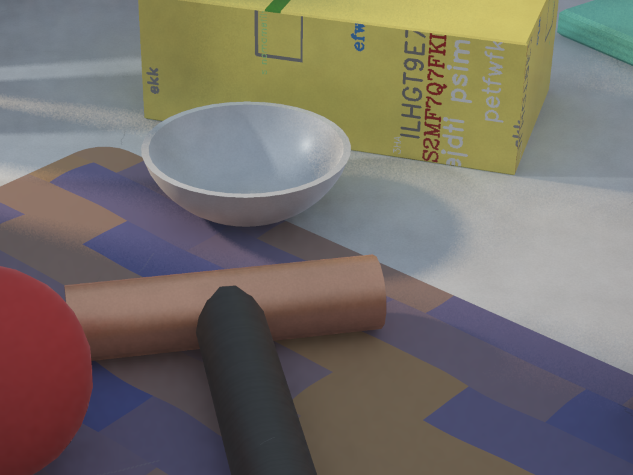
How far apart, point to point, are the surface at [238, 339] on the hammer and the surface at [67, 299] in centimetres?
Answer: 6.2 centimetres
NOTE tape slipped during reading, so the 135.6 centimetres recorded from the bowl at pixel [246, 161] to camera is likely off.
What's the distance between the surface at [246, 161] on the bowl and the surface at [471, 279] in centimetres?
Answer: 12.2 centimetres
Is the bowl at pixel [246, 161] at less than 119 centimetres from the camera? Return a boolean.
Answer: True
